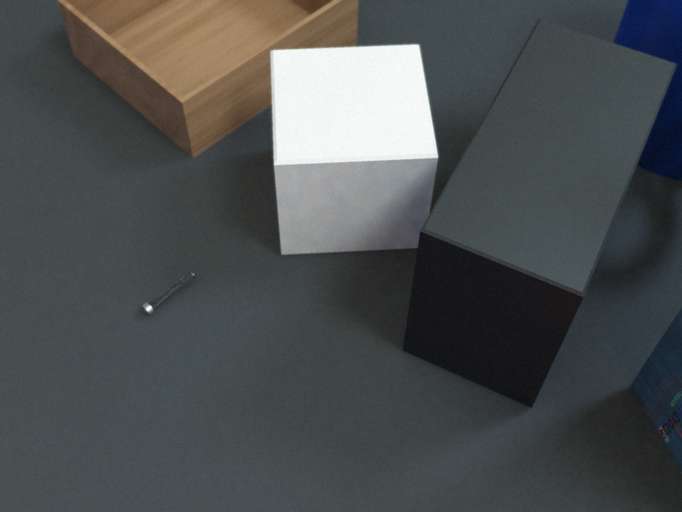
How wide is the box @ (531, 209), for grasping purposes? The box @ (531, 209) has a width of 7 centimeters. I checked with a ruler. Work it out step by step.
True size = 7.0 cm (your figure)
No estimate is needed, so the answer is 7.0 cm.
